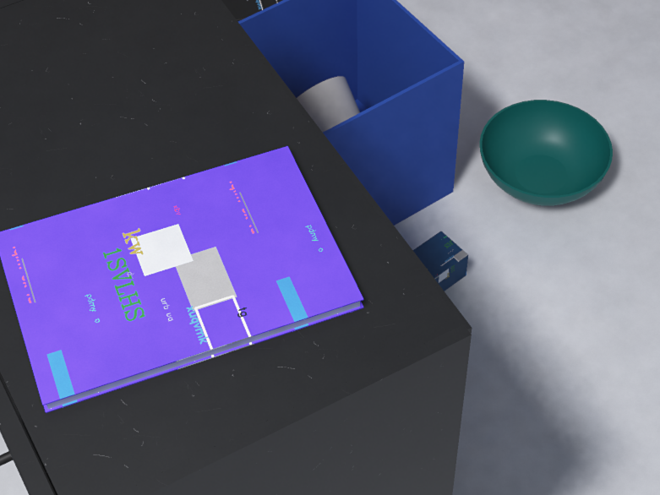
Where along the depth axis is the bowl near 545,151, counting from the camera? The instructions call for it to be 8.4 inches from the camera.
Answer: Depth: 62.5 inches.
